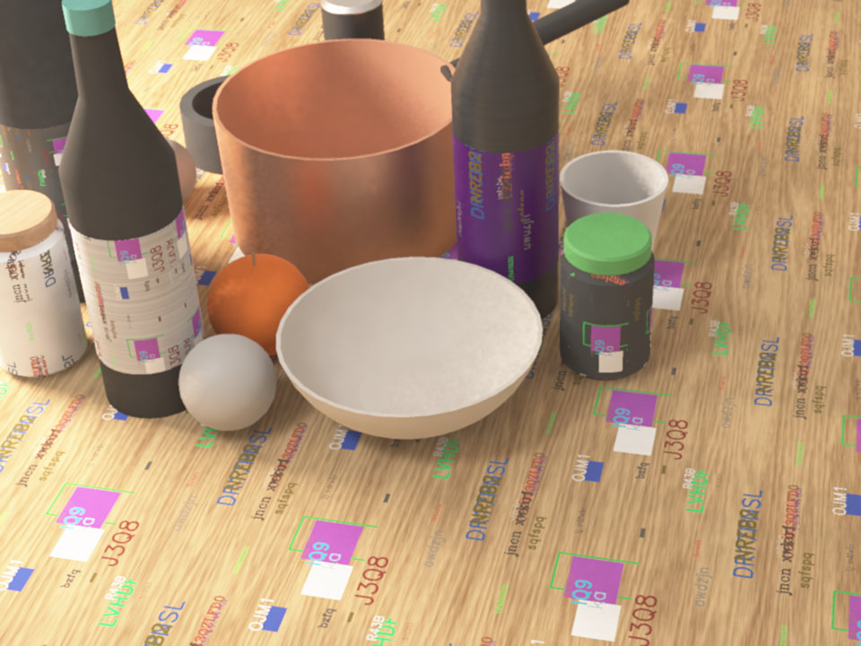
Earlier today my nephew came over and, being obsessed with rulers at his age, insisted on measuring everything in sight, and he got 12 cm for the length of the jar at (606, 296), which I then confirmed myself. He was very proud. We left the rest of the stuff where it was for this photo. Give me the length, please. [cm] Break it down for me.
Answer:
Real size ≈ 12.0 cm (from the question)
No estimate is needed, so the answer is 12.0 cm.
